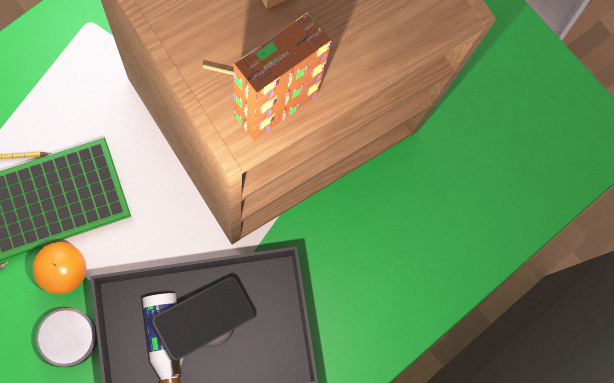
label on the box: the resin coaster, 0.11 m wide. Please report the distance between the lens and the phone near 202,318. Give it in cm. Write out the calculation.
Real size ≈ 6.9 cm
Endpoints: (191, 296), (214, 339)
Size in the image = √((214 - 191)² + (339 - 296)²) = 49 px
Focal length ≈ 990 px
Distance from the camera = focal length × real size / size in the image = 990 × 6.9 / 49 = 139.4 cm
